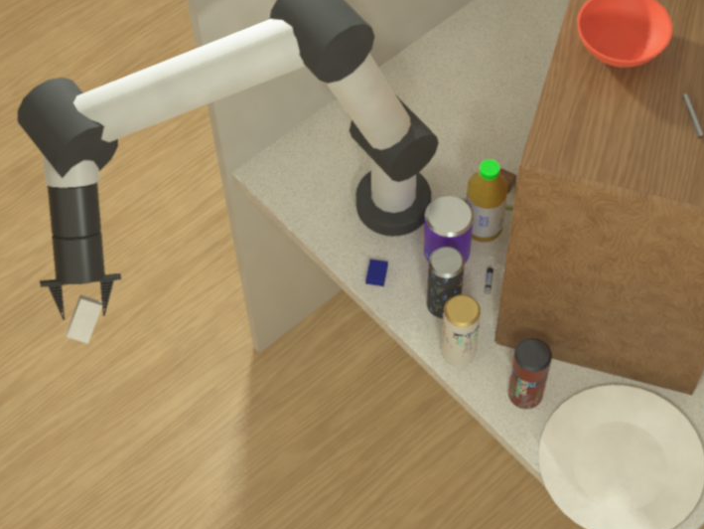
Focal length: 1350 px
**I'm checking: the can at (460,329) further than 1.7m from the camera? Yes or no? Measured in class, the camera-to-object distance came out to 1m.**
no

